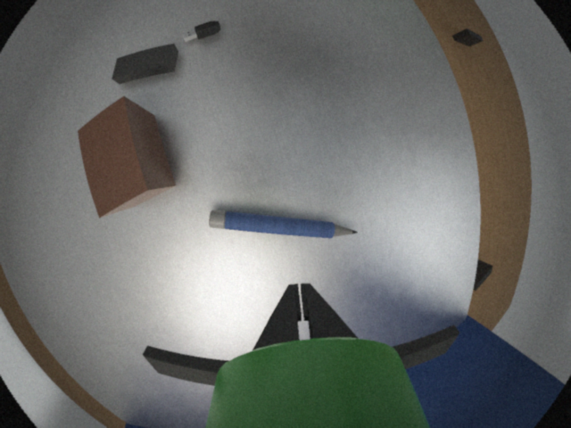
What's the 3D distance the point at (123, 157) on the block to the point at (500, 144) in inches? 112.5 in
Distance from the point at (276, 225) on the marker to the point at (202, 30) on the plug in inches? 7.3 in
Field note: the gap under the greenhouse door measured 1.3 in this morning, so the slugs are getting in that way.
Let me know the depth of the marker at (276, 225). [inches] 6.2 in
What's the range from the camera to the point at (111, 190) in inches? 3.8 in
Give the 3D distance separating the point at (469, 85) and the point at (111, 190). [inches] 93.2 in
